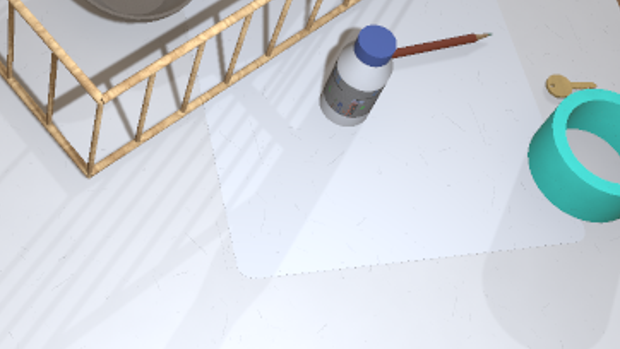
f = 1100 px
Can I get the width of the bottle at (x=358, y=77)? about 4 cm
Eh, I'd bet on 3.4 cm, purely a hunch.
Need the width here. about 4 cm
